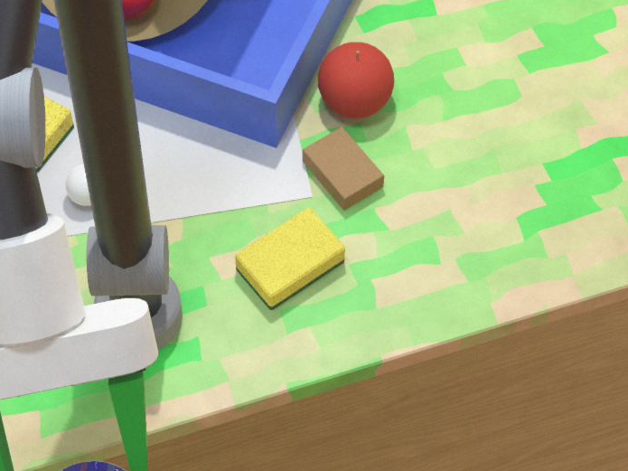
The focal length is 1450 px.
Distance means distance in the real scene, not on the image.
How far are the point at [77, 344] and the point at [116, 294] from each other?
about 36.1 cm
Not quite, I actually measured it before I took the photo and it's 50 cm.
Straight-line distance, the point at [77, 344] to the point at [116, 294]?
50 cm
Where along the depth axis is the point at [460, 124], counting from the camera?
about 203.6 cm
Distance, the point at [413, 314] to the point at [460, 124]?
about 31.1 cm
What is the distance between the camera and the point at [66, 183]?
about 192.9 cm
